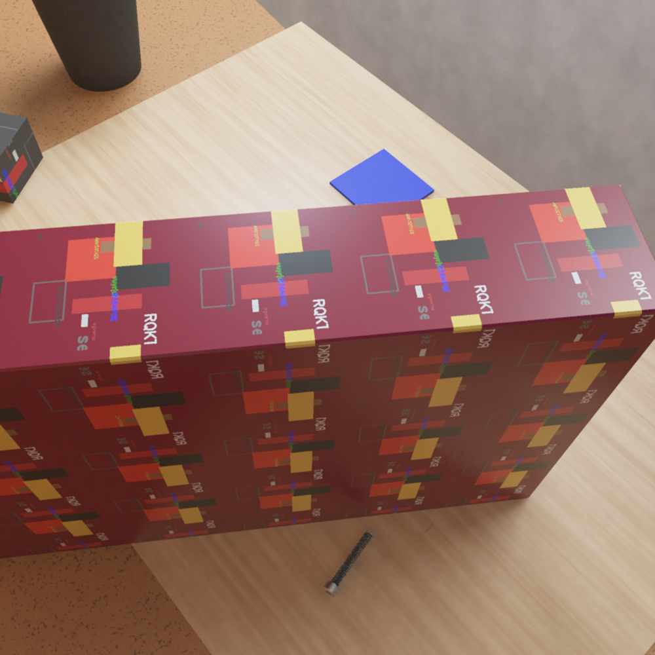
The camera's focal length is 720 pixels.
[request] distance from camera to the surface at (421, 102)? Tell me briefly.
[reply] Somewhere near 1006 mm.
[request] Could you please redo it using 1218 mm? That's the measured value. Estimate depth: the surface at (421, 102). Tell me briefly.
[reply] From what you told me, 1218 mm.
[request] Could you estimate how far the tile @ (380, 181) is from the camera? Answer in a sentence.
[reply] The depth is 621 mm.
